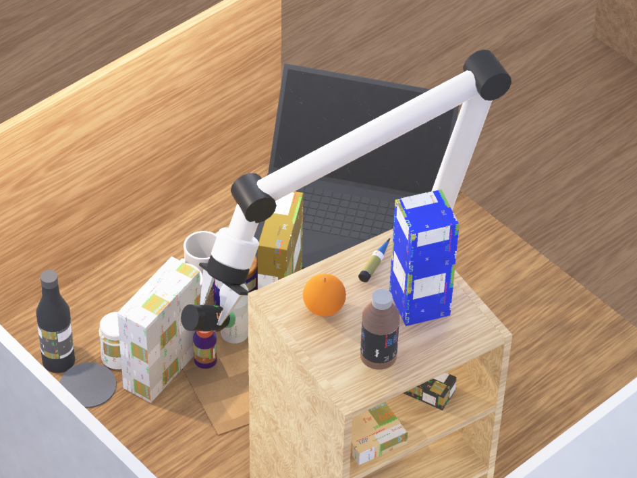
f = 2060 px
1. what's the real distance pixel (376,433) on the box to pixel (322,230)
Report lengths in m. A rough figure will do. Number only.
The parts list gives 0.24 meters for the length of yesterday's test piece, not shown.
0.9
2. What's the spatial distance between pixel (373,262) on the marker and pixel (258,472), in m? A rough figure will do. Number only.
0.5
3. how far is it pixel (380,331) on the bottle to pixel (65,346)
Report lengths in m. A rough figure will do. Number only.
0.9
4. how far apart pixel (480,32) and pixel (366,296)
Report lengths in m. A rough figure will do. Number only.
2.3
